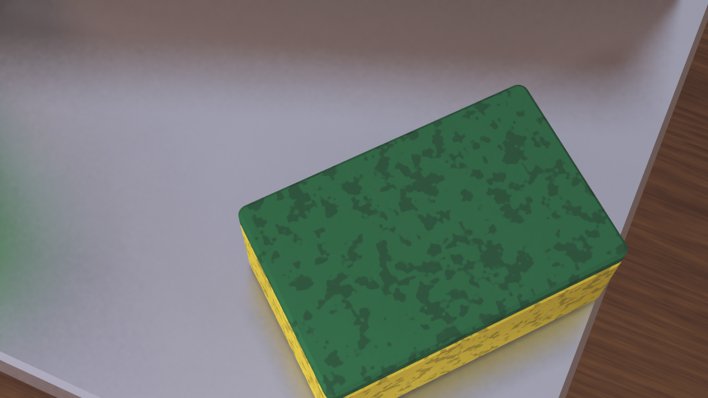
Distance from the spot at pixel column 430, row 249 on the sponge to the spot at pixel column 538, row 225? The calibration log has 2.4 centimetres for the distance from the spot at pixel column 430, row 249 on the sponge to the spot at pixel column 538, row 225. 2.4 centimetres
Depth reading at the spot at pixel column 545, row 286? 23.4 centimetres
